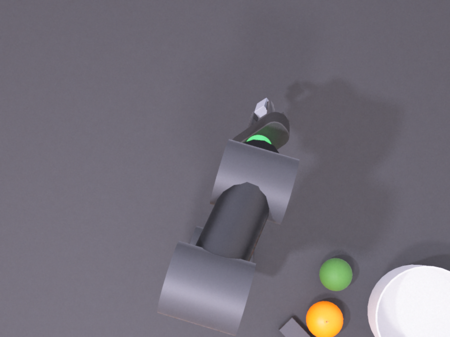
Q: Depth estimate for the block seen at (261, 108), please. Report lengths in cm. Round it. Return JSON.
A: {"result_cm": 149}
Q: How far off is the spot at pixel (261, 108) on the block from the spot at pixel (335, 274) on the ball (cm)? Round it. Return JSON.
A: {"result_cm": 37}
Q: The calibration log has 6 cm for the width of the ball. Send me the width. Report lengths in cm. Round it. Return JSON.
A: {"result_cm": 6}
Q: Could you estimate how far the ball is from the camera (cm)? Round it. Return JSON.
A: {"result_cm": 150}
